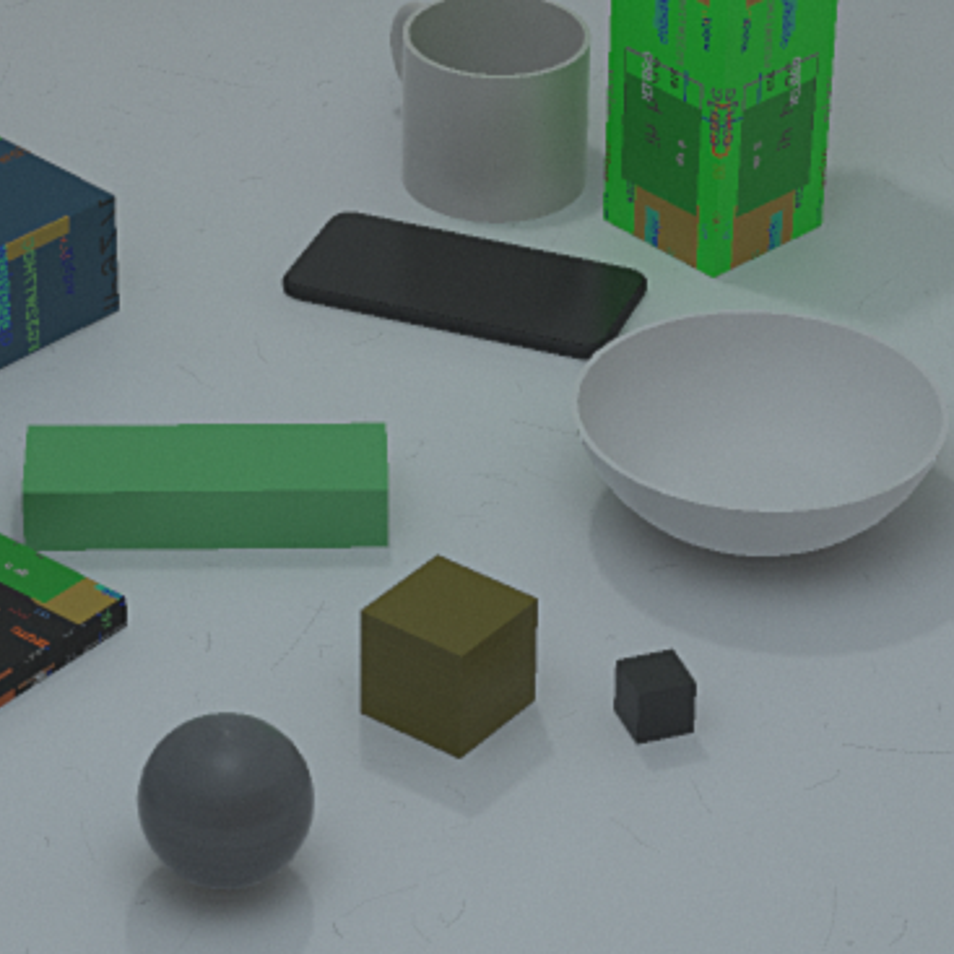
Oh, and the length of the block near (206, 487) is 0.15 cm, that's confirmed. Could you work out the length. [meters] It looks closer to 0.15 m, so I'd double-check that 0.15 cm.
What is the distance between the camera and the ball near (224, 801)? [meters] approx. 1.56 m
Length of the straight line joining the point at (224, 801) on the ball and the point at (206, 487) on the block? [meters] approx. 0.25 m
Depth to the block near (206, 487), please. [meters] approx. 1.78 m
